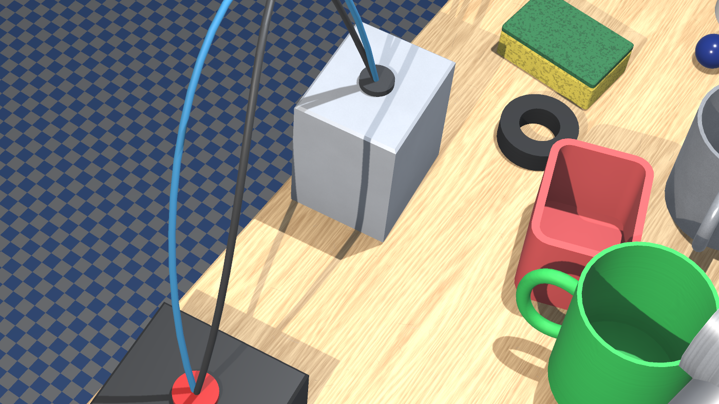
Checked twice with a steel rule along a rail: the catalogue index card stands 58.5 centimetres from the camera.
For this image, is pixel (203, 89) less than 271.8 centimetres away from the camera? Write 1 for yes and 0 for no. 1
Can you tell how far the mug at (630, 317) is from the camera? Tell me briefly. Depth: 93.4 centimetres.
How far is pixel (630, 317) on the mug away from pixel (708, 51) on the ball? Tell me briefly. approx 26.2 centimetres
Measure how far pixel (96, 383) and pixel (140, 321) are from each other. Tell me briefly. 11 centimetres or so.
